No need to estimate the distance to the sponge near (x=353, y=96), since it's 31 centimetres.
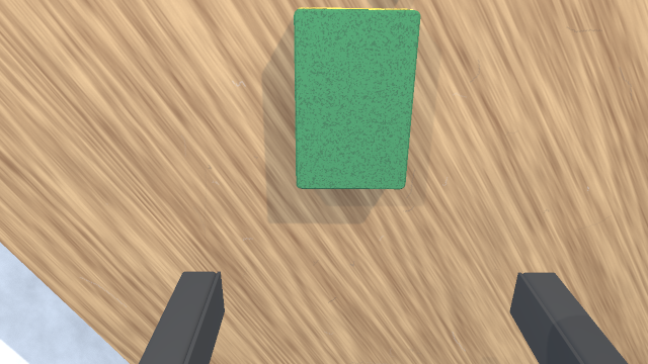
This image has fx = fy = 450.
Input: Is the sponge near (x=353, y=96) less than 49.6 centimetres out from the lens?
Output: Yep.
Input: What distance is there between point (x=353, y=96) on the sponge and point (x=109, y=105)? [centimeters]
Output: Approx. 18.8 centimetres.
